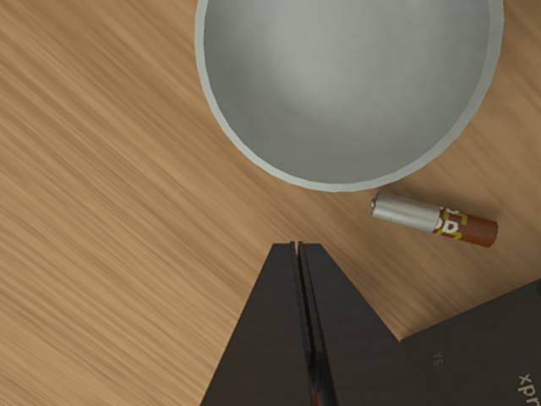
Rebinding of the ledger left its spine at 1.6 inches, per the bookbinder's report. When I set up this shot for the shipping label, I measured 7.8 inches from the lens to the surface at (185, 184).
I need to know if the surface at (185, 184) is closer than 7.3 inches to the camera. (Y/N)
N
